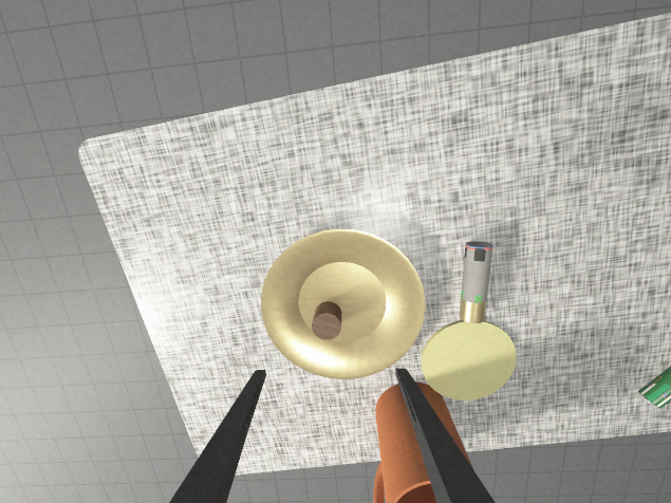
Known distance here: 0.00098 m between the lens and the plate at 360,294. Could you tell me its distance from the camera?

0.00098 m can't be right. It looks like about 0.264 m.

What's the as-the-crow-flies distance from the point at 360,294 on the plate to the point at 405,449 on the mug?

0.129 m

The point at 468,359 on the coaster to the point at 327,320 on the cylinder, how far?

0.149 m

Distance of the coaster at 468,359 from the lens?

0.277 m

